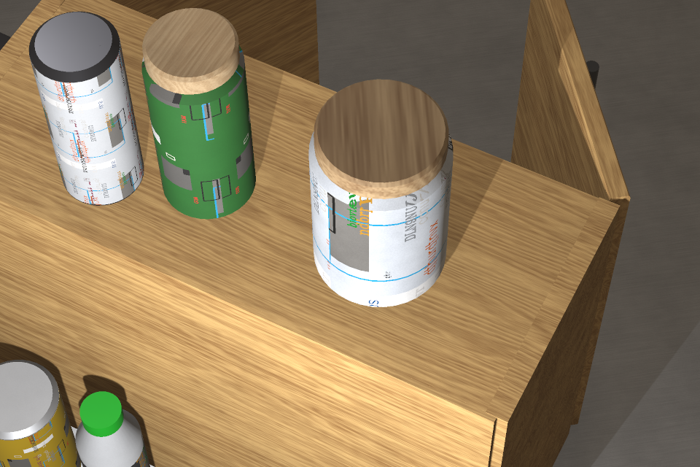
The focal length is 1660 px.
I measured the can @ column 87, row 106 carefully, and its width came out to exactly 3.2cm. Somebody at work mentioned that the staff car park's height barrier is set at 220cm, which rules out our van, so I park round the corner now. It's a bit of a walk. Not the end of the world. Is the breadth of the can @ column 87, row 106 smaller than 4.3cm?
Yes

